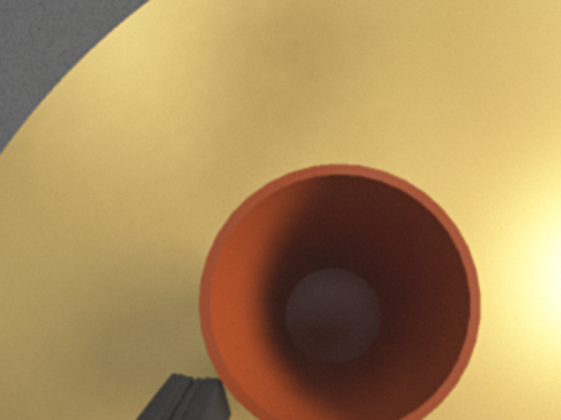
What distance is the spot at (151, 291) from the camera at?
17.9 centimeters
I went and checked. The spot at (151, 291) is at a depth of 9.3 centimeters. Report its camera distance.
9.3 centimeters
